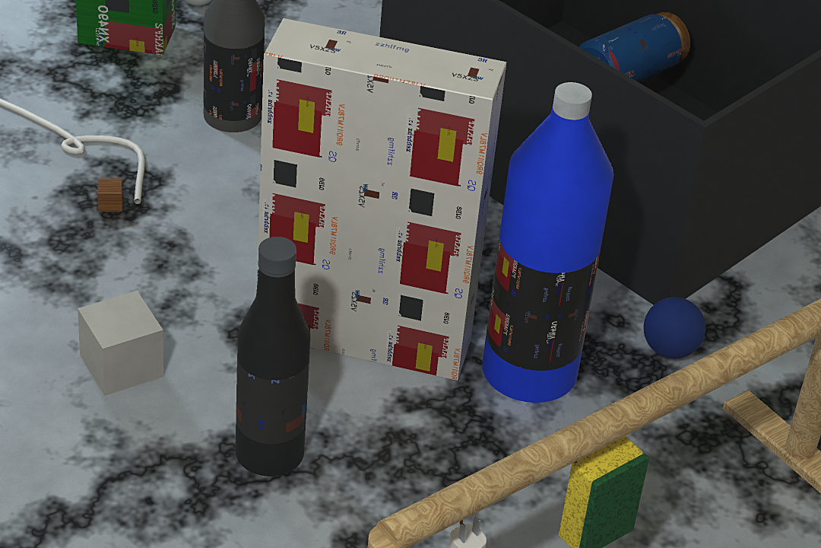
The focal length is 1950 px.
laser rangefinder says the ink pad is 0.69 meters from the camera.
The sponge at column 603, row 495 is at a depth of 1.49 meters.
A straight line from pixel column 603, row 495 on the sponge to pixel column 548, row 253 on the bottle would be 0.24 meters long.
